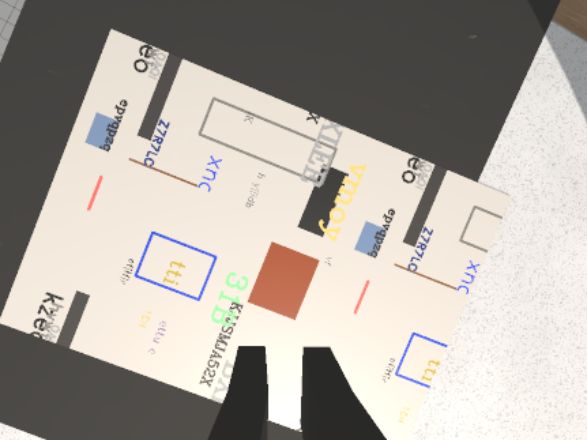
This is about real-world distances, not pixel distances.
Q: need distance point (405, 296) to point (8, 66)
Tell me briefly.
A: ~309 millimetres
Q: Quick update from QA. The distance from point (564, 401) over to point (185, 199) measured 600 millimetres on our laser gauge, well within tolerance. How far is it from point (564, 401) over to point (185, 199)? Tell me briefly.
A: I get 600 millimetres.
